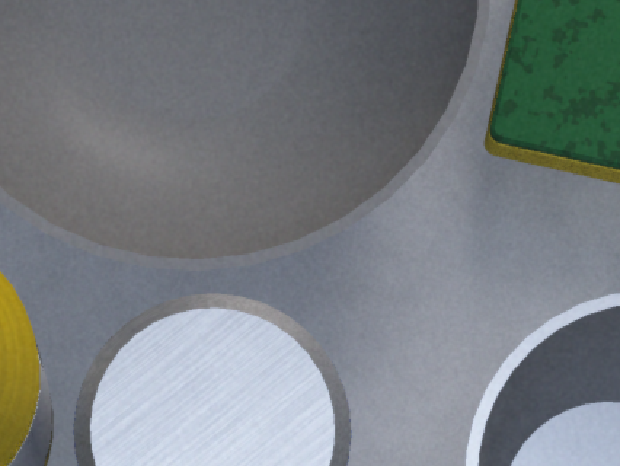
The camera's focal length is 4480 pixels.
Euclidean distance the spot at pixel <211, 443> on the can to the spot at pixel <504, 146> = 6 inches
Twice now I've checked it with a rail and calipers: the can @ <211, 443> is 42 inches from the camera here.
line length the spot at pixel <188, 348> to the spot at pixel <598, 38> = 7 inches
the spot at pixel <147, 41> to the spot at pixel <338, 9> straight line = 2 inches
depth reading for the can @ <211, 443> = 42 inches
